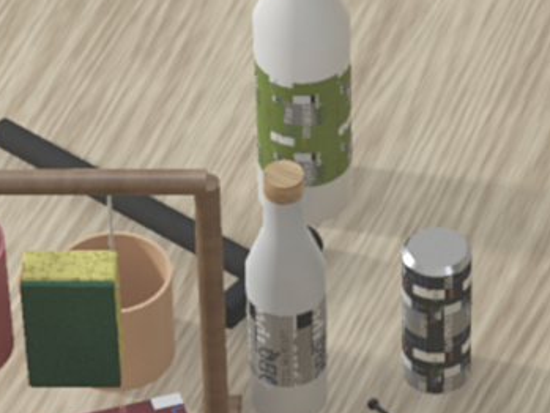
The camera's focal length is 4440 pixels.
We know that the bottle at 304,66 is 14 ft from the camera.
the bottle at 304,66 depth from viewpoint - 14 ft
